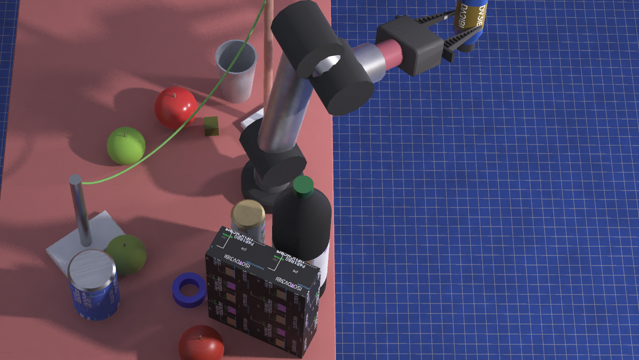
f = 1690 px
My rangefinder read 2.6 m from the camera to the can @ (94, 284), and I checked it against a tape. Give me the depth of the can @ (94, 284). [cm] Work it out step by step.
Distance from the camera ~ 260.0 cm (your figure)
Answer: 260.0 cm
